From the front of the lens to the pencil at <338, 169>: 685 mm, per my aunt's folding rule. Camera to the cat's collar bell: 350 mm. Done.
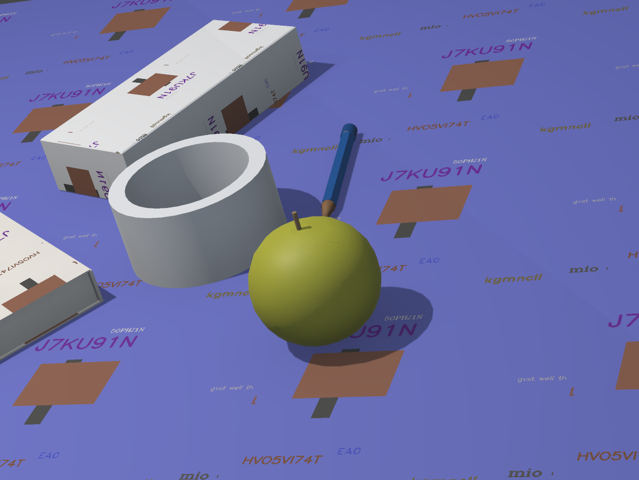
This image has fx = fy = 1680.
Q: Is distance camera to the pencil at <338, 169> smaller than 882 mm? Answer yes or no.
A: yes
